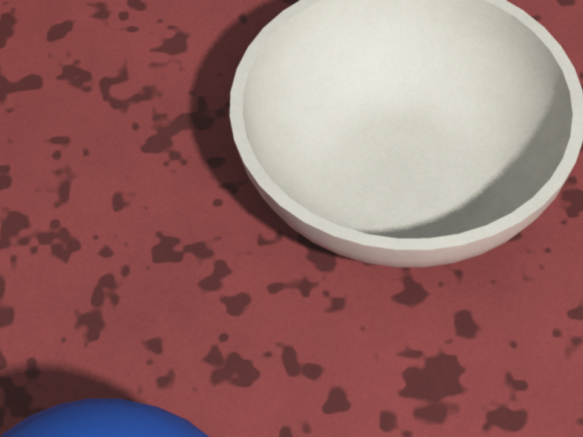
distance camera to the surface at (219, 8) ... 41.7 cm
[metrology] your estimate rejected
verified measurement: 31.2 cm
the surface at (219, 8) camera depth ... 31.2 cm
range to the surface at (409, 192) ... 28.1 cm
